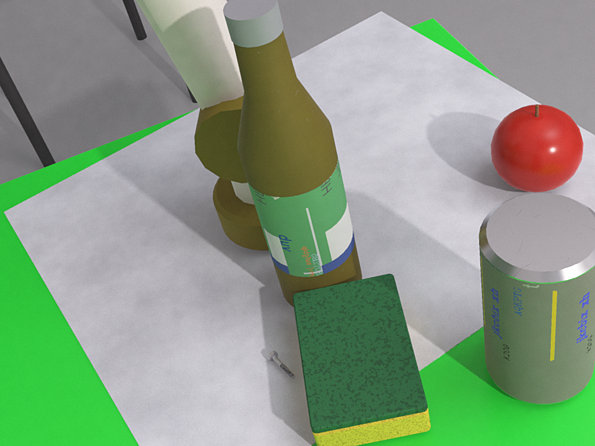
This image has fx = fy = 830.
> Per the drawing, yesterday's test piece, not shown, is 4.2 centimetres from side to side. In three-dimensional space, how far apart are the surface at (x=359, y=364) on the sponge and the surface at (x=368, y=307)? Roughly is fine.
approximately 5 centimetres
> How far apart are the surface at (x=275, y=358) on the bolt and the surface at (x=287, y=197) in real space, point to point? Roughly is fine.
approximately 12 centimetres
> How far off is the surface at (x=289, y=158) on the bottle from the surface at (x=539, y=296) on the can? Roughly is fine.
approximately 16 centimetres
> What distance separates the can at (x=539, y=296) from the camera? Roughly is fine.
approximately 43 centimetres
